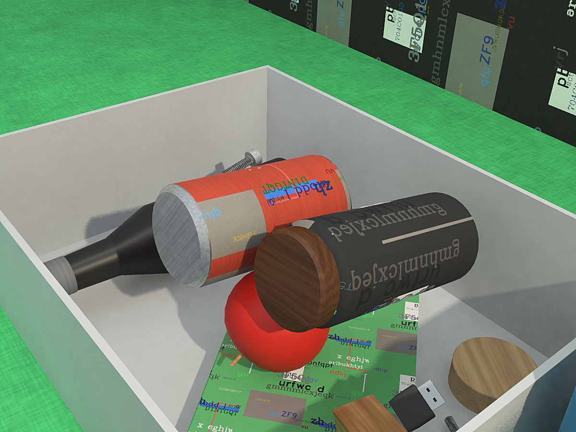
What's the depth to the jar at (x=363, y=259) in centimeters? 36.6
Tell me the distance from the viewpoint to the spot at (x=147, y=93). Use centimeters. 88.1
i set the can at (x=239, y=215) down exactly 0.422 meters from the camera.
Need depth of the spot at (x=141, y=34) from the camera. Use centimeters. 115.2
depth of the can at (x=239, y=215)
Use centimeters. 42.2
